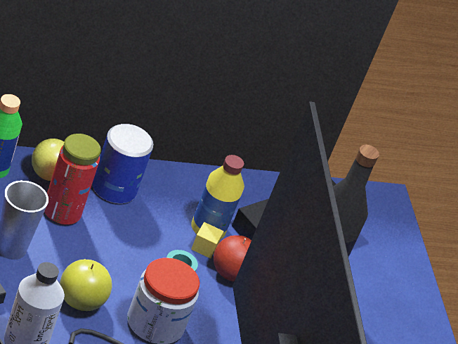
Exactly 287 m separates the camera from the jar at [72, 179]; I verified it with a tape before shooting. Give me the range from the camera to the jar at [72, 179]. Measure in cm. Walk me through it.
287 m can't be right, so I'll go by the picture.
True size: about 6.0 cm
Edge pixels: (53, 173), (91, 184)
Size in the image = sqrt((91 - 53)^2 + (184 - 173)^2) = 40 px
Focal length: about 1890 px
Depth = focal length * true size / size in the image = 1890 * 6.0 / 40 = 283.5 cm
